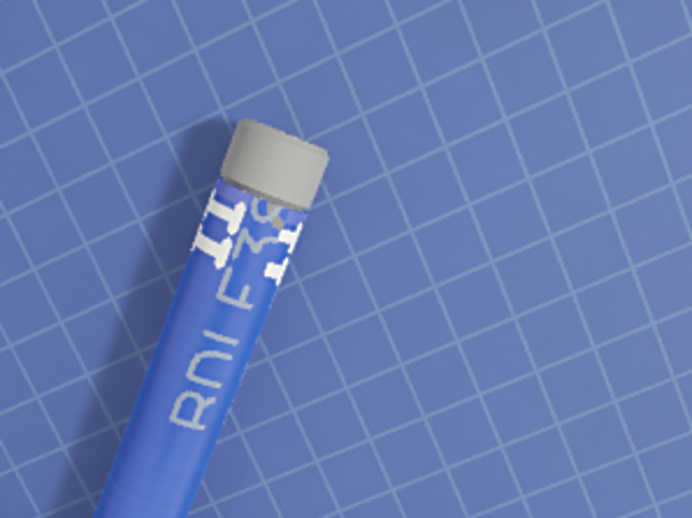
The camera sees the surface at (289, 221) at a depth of 0.145 m.
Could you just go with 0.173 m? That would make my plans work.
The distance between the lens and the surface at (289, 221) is 0.145 m.
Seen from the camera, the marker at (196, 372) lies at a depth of 0.145 m.
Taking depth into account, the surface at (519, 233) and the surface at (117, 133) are 0.066 m apart.
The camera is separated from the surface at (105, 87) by 0.155 m.
